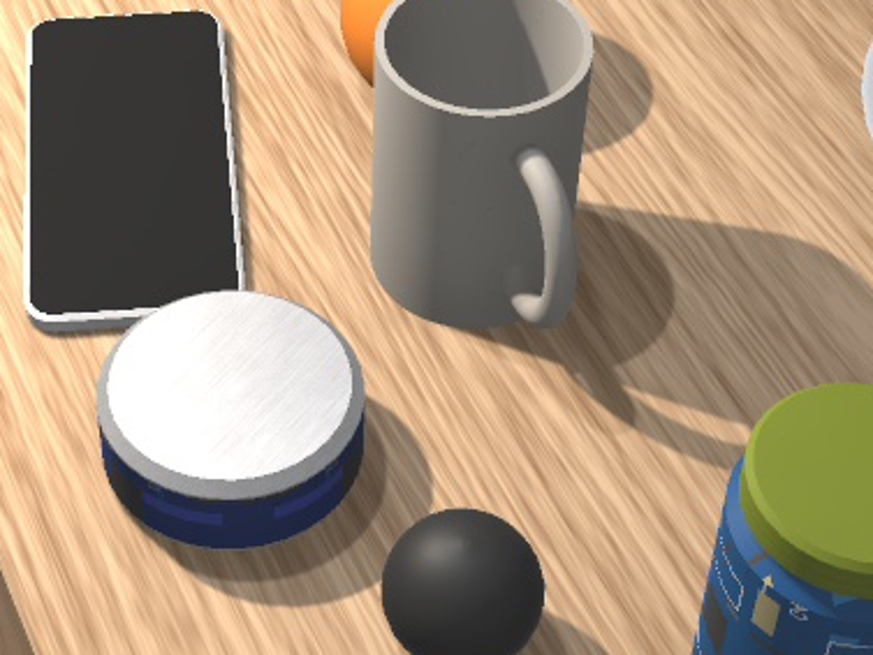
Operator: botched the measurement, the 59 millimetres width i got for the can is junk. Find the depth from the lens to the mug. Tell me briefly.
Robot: Approximately 703 millimetres.
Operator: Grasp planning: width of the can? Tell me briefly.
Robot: 82 millimetres or so.
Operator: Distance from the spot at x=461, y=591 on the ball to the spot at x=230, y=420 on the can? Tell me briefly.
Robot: About 98 millimetres.
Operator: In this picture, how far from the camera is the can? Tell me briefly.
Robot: About 689 millimetres from the camera.
